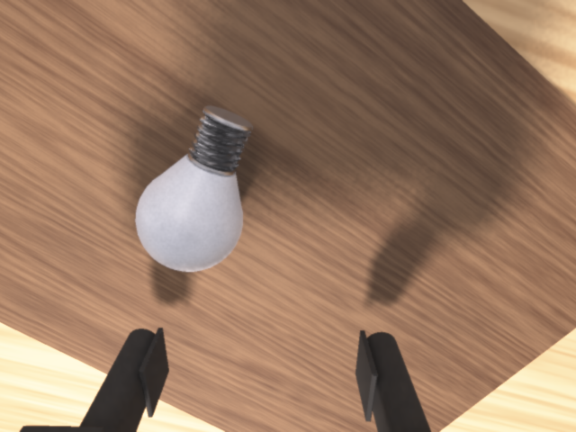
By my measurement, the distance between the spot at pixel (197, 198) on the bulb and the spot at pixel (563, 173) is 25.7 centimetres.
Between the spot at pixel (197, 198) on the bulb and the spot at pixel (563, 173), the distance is 25.7 centimetres.
